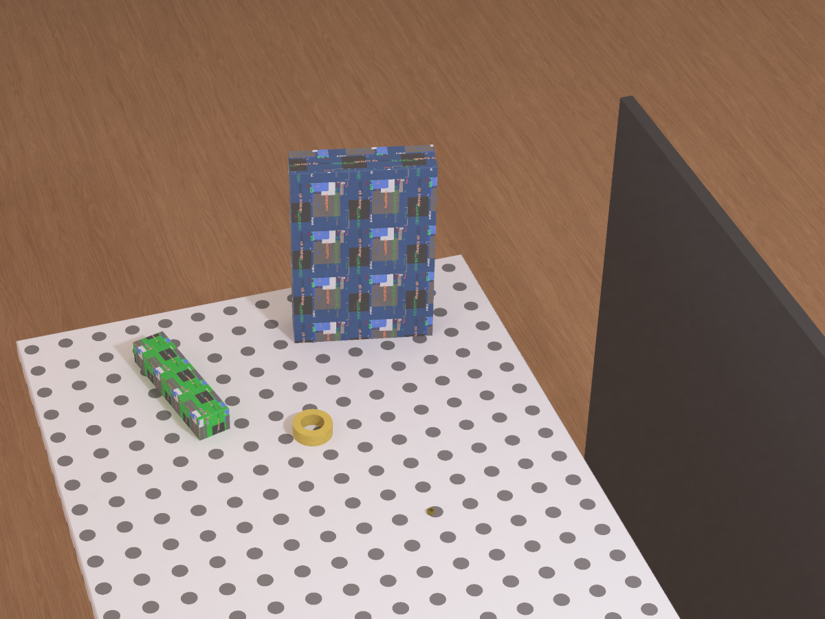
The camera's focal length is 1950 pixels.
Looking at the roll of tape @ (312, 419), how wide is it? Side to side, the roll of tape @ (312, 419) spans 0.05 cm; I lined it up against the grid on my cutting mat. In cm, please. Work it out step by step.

0.05 cm can't be right, so I'll go by the picture.
Distance from the camera ~ 260.5 cm
Edges: (293, 427), (332, 427)
Size in the image = 332 - 293 = 39 px
Physical size = distance from the camera * size in the image / focal length = 260.5 * 39 / 1950 = 5.2 cm
